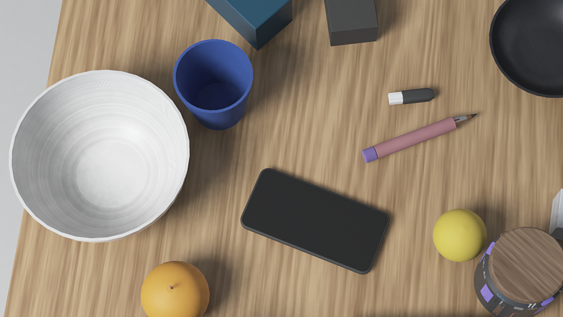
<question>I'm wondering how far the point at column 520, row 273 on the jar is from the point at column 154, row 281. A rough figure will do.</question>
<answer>37 centimeters.</answer>
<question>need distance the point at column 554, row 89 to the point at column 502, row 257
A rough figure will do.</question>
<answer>25 centimeters.</answer>
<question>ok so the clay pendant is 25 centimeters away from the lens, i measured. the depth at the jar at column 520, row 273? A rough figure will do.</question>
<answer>106 centimeters.</answer>
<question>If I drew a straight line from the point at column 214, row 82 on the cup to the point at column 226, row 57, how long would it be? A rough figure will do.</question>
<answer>6 centimeters.</answer>
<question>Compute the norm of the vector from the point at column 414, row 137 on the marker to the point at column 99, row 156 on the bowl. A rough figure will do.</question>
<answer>35 centimeters.</answer>
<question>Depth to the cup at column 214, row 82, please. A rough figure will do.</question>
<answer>123 centimeters.</answer>
